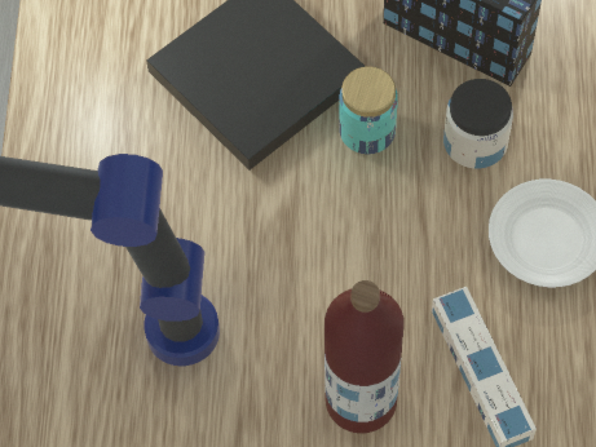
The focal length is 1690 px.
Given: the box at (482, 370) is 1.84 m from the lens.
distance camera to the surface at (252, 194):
1.98 m
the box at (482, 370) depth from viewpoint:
1.84 m
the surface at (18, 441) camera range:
1.85 m
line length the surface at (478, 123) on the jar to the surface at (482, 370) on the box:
0.29 m
